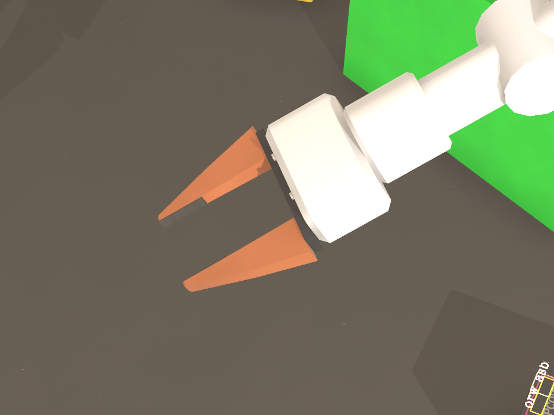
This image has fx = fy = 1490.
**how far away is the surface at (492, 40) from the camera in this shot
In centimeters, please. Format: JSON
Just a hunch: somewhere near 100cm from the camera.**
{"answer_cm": 93.6}

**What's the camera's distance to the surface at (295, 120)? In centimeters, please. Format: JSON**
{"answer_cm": 96.4}

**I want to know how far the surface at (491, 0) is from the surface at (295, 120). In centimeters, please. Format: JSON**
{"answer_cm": 52.3}

